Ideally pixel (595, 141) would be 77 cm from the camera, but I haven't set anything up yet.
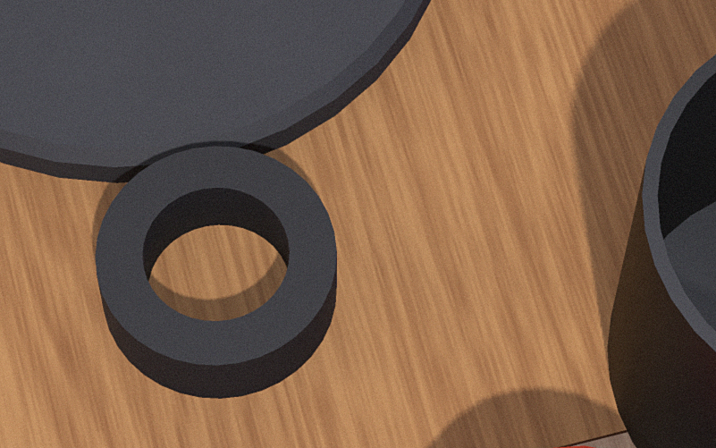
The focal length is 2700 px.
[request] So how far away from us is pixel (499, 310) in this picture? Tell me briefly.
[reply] Seen from the camera, pixel (499, 310) lies at a depth of 60.1 cm.
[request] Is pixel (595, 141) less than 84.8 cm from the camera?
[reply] Yes
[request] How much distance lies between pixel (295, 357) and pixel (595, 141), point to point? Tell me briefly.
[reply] In the real scene, pixel (295, 357) and pixel (595, 141) are separated by 8.9 cm, point to point.
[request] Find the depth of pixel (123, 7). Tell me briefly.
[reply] Pixel (123, 7) has a depth from the camera of 61.8 cm.
